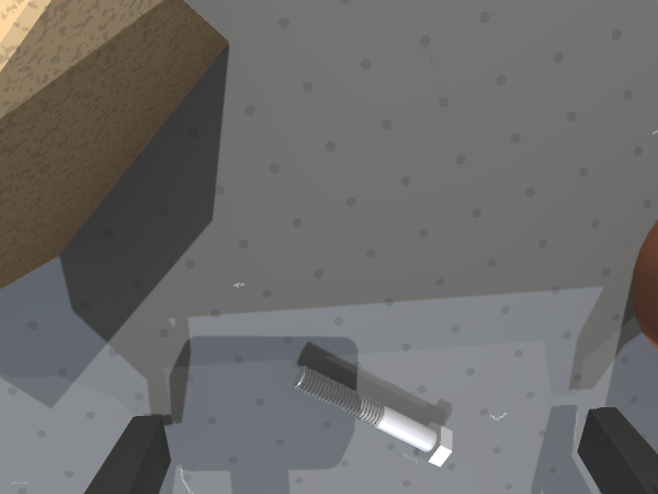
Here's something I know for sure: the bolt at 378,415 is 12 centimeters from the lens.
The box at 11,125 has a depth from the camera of 4.9 centimeters.
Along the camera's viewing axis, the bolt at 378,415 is 12 centimeters out.
